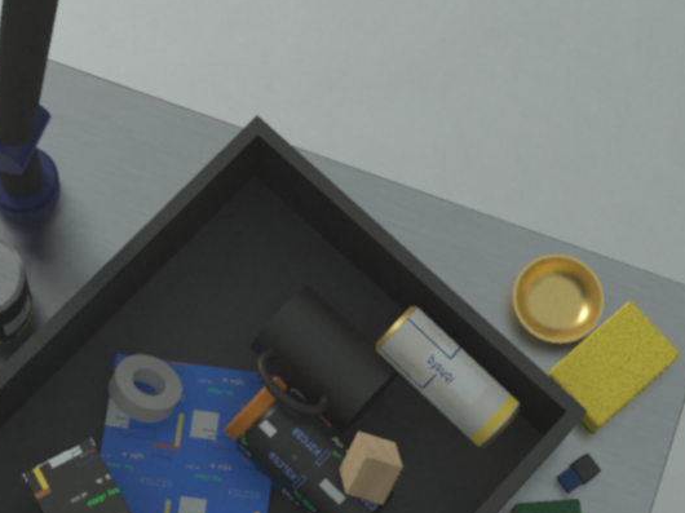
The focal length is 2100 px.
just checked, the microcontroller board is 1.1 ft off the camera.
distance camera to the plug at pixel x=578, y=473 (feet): 6.4
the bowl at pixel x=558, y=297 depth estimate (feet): 6.6
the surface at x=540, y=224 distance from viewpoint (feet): 9.5
